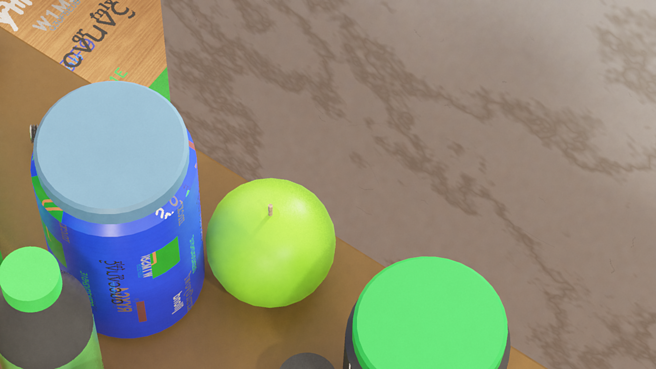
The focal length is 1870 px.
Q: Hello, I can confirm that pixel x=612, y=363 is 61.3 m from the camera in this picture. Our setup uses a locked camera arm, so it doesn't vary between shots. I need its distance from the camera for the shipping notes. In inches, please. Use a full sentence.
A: It looks closer to 61.3 in, so I'd double-check that 61.3 m.
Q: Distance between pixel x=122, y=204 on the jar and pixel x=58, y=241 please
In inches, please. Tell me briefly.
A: Roughly 2.4 in in a straight line.
